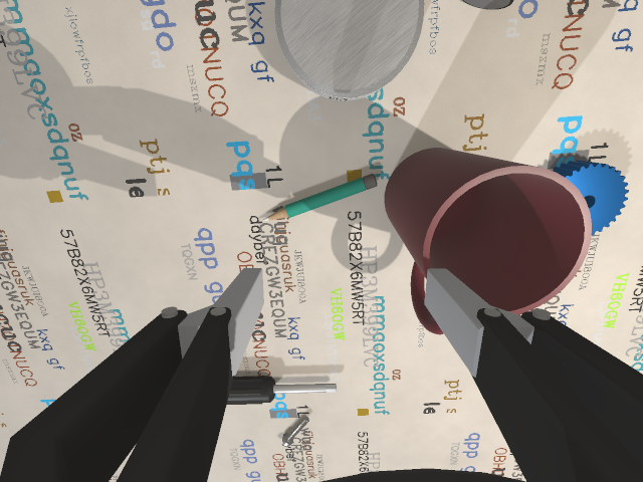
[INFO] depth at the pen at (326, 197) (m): 0.239
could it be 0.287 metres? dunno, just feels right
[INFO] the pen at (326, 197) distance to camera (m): 0.239
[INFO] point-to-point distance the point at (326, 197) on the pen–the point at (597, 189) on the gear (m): 0.19
